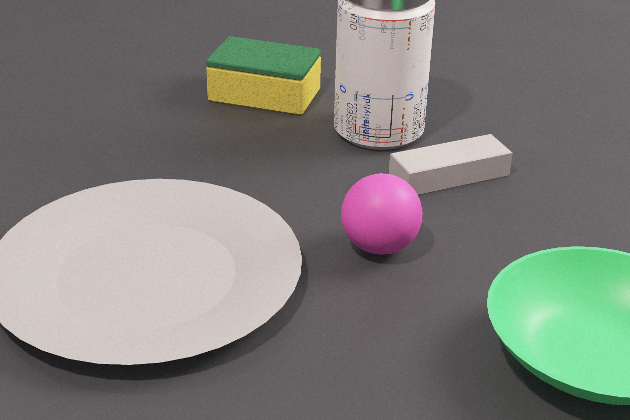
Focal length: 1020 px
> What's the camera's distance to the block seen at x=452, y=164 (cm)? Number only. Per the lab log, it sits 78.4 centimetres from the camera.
78.4
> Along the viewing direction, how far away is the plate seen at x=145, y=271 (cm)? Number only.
69
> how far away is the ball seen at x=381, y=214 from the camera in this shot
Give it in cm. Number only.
68.3
